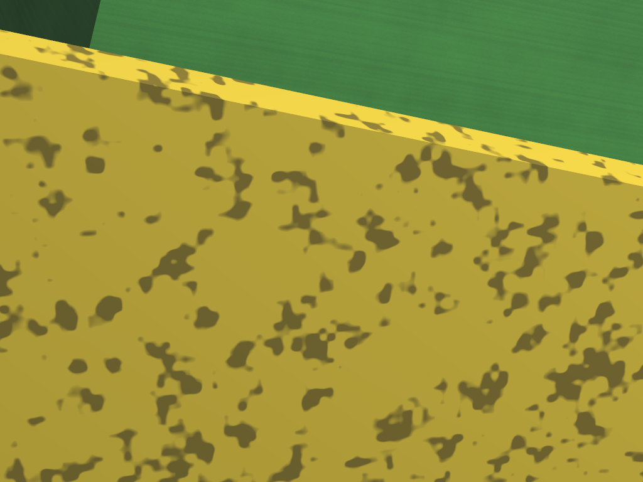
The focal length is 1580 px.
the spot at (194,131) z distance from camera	45.1 cm.
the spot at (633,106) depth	87.9 cm.
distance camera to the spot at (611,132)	88.2 cm.
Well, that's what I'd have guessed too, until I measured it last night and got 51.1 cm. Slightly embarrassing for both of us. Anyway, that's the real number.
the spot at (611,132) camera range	51.1 cm.
